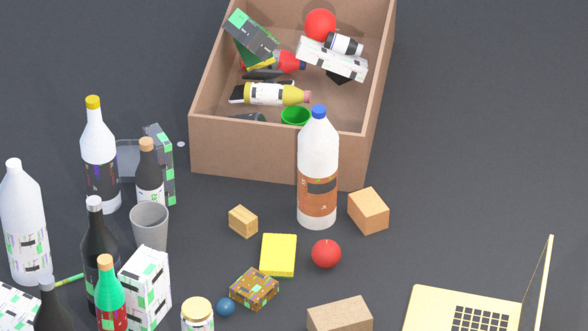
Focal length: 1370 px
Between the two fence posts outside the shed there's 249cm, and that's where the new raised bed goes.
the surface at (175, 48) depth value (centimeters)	353
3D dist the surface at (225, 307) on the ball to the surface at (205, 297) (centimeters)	8
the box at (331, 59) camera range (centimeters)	329
